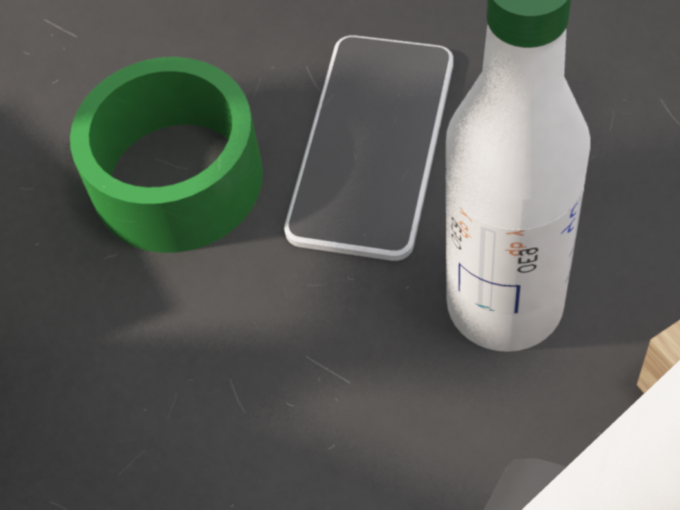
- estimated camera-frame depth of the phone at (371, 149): 0.681 m
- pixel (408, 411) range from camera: 0.608 m
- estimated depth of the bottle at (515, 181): 0.497 m
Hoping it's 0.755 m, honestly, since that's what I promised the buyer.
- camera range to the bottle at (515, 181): 0.497 m
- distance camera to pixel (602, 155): 0.677 m
